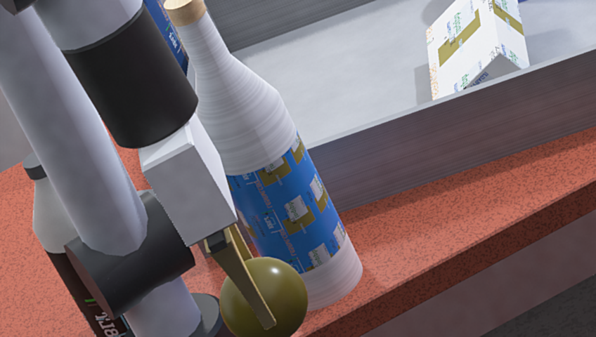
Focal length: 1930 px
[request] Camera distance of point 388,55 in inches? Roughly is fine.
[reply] 78
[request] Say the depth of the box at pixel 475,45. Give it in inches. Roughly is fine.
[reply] 71
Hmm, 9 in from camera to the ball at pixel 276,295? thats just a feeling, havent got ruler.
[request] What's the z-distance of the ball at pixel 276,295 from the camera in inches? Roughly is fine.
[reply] 47
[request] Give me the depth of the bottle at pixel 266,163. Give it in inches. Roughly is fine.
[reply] 63
